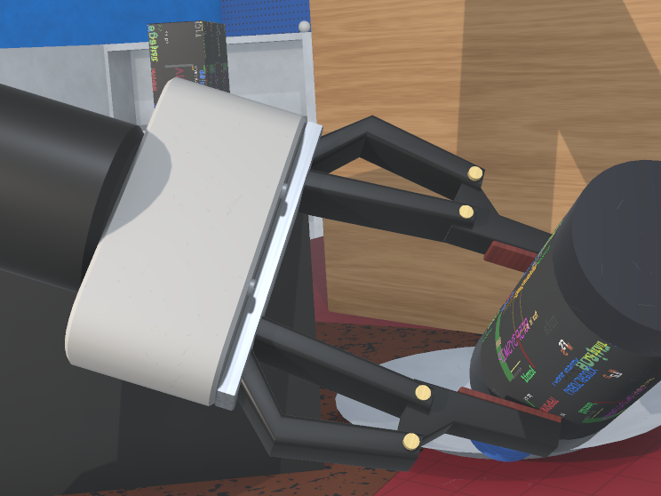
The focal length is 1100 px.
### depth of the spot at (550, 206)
Approximately 1001 millimetres.

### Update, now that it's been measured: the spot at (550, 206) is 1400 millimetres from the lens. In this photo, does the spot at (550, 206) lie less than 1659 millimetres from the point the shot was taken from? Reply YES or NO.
YES

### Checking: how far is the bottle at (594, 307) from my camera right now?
The depth is 379 millimetres.

